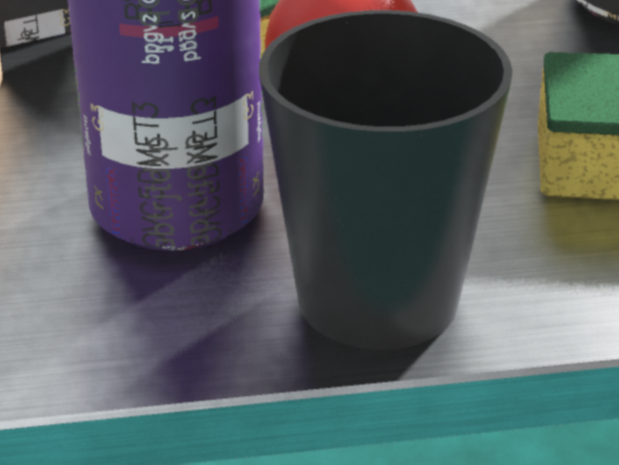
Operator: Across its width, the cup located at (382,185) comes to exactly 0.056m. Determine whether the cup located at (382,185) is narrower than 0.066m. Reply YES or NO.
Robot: YES
